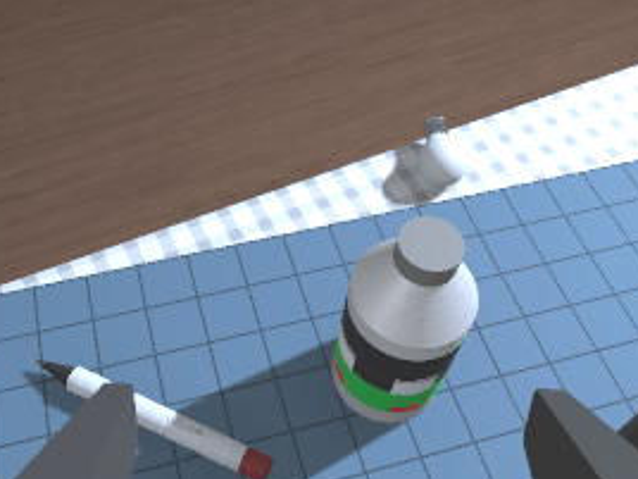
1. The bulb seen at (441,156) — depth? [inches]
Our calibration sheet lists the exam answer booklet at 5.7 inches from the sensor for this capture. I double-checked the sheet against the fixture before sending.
around 19.7 inches
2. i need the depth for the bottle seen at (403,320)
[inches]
around 13.5 inches
